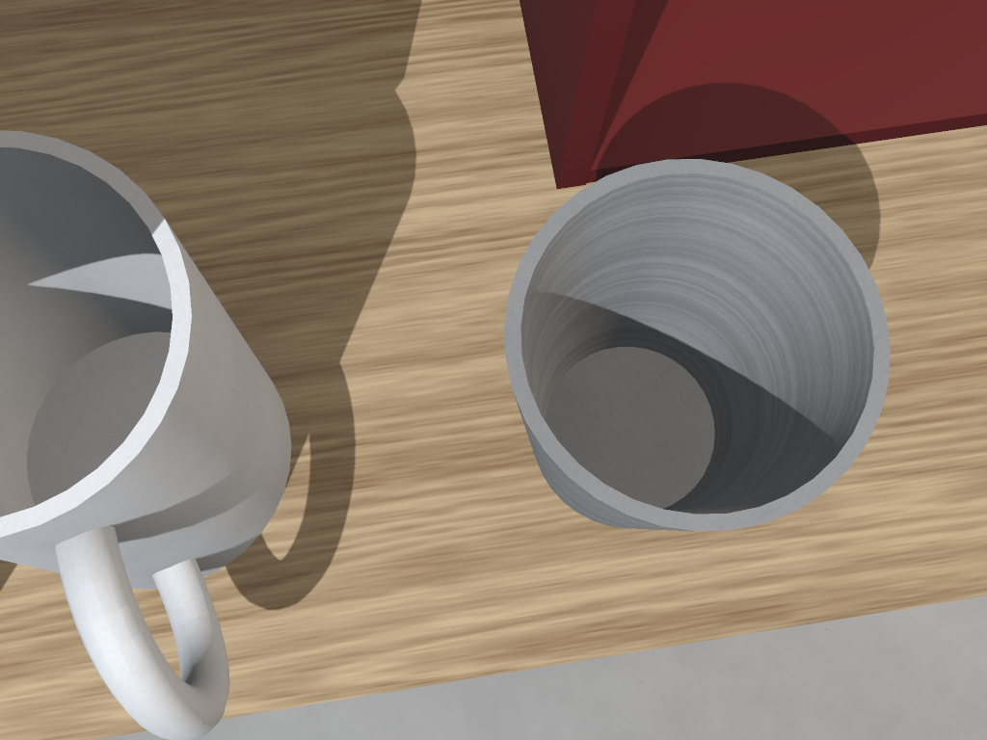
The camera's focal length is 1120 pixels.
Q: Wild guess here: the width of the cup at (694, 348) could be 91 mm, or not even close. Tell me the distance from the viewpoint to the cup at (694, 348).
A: 276 mm.
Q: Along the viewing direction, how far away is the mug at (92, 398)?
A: 280 mm.
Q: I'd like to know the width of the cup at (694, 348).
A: 70 mm.
